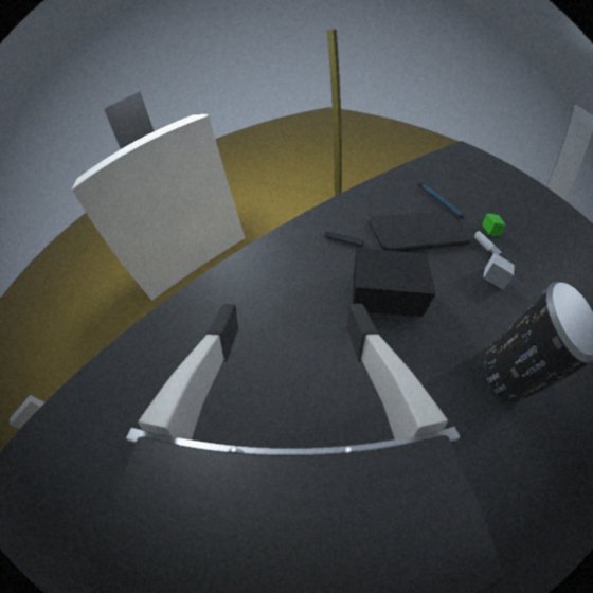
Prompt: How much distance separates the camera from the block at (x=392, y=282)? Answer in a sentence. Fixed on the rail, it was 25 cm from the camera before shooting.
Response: That's 25 cm.

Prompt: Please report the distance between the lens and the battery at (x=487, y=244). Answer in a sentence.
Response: It's 31.9 cm away.

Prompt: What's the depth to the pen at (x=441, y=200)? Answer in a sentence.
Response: The camera is 41.1 cm from the pen at (x=441, y=200).

